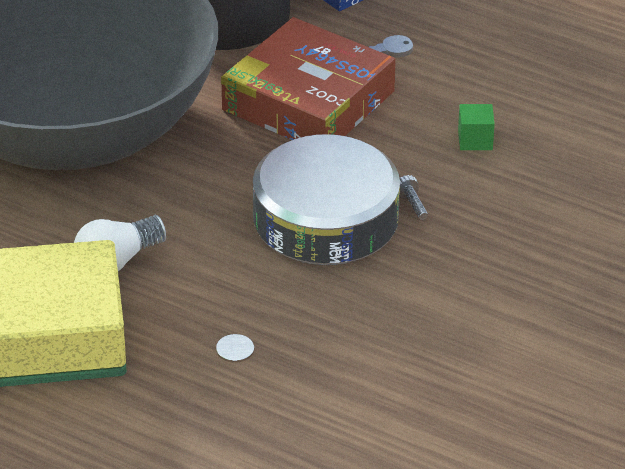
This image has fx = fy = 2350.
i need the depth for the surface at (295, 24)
The surface at (295, 24) sits about 1.48 meters away.
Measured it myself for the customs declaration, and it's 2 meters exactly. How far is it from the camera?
2 meters, as you mentioned.
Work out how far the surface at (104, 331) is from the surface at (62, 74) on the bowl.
I get 0.37 meters.
